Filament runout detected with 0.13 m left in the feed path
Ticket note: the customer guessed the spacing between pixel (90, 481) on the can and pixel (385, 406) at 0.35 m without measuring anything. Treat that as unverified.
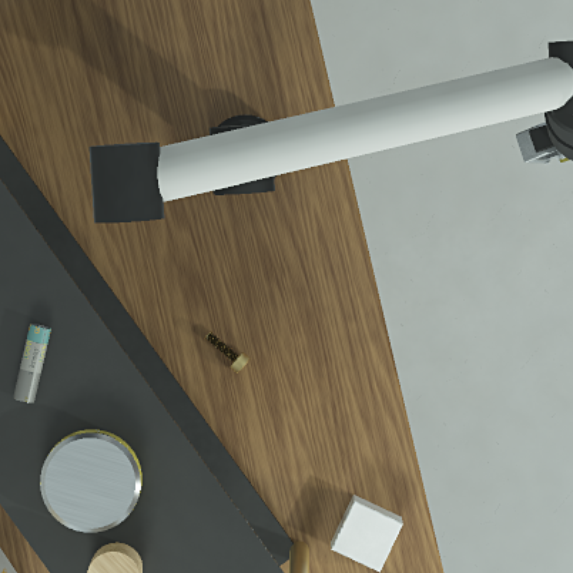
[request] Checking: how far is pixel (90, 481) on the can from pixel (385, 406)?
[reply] 0.4 m
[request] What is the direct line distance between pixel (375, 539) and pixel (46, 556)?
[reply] 0.36 m
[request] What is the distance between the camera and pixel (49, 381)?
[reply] 3.18 m
